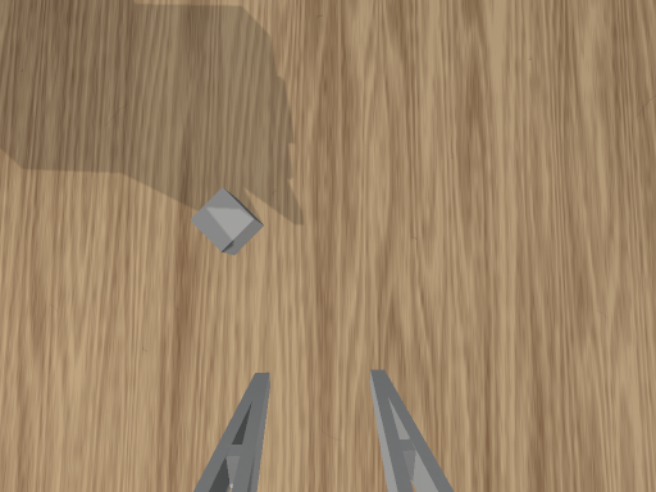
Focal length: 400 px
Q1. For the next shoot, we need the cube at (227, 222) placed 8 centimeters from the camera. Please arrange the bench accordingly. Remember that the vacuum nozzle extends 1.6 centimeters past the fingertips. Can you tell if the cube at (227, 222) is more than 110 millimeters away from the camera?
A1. yes

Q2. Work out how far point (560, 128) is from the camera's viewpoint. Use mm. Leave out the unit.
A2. 172

